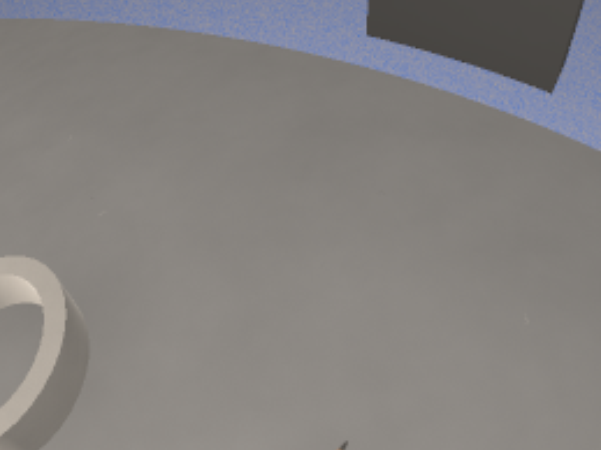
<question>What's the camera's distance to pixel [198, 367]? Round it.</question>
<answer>I'd estimate 19 centimetres.</answer>
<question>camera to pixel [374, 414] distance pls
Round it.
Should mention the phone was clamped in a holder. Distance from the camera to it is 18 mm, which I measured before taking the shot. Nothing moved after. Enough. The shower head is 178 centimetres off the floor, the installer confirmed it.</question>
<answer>About 18 centimetres, going by the photo. Is 18 mm a typo?</answer>
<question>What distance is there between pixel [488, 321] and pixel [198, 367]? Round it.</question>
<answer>About 12 centimetres.</answer>
